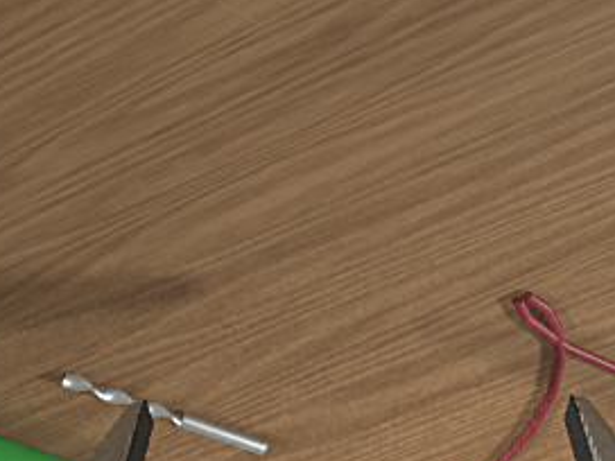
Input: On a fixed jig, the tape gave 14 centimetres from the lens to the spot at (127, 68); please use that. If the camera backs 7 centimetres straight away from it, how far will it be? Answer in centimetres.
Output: That would be 21 centimetres.
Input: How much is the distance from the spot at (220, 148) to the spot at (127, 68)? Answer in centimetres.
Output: I get 2.4 centimetres.
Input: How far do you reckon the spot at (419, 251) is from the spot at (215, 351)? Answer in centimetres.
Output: 5.9 centimetres
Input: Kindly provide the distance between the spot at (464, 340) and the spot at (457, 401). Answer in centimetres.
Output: 2.3 centimetres
